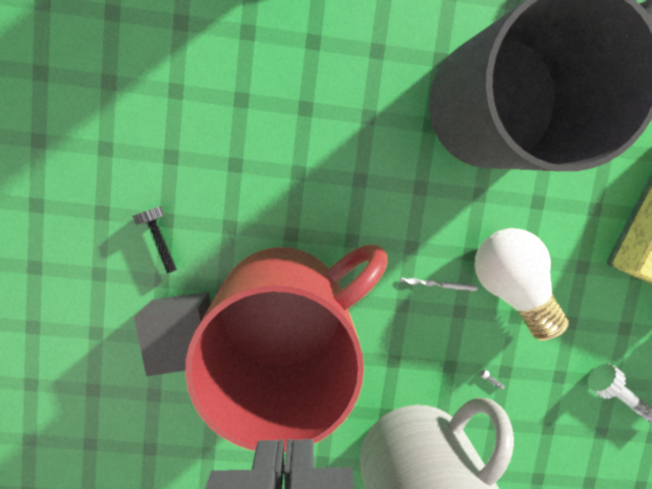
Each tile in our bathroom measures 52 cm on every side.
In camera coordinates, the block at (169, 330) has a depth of 31 cm.
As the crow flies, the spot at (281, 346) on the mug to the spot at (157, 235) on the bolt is 11 cm.
